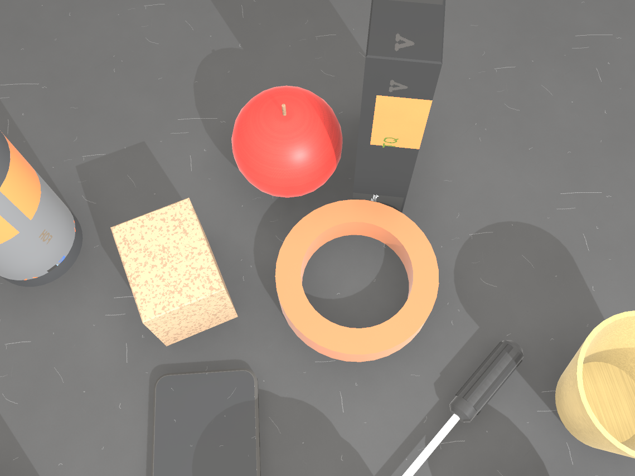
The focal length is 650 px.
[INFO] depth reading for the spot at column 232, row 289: 459 millimeters.
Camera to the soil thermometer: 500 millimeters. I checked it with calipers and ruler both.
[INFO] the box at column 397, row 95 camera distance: 339 millimeters.
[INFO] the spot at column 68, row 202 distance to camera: 486 millimeters.
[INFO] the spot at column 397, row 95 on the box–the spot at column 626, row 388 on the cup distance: 254 millimeters.
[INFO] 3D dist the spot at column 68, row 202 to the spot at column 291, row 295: 189 millimeters.
